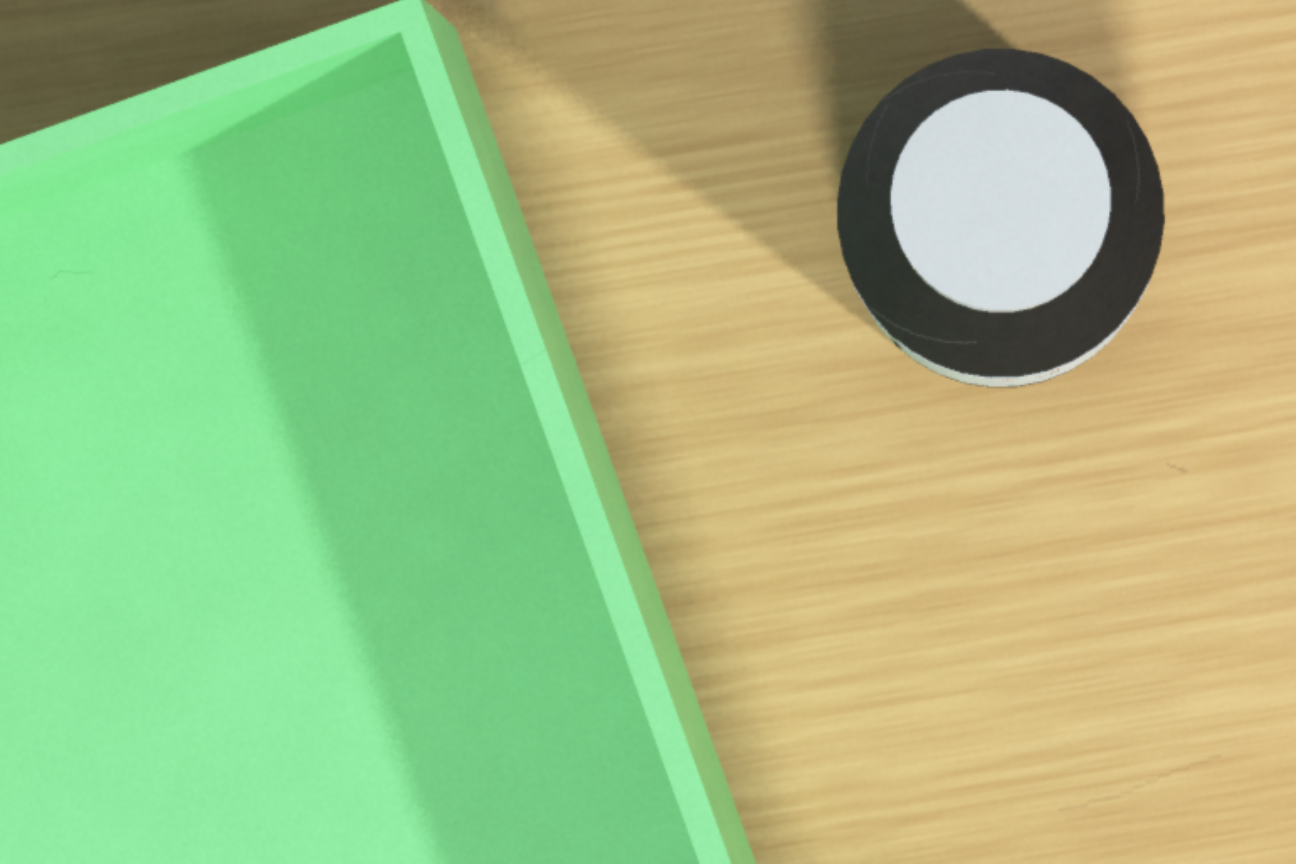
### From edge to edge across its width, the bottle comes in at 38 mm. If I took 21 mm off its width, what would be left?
17 mm.

